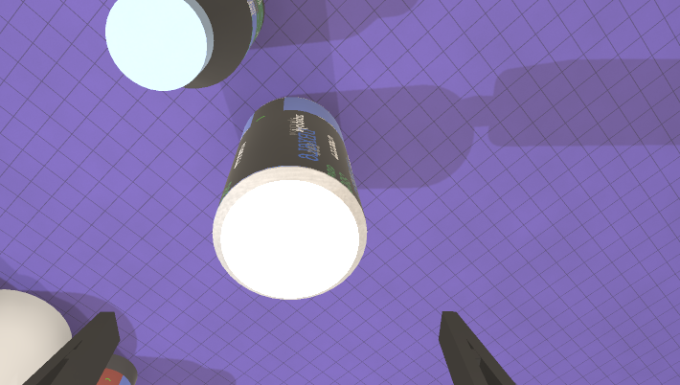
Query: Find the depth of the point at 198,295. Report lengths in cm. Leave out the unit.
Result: 34.8
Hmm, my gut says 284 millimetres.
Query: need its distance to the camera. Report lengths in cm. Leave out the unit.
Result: 34.8
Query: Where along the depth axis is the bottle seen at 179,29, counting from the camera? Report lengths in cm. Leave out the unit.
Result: 13.7
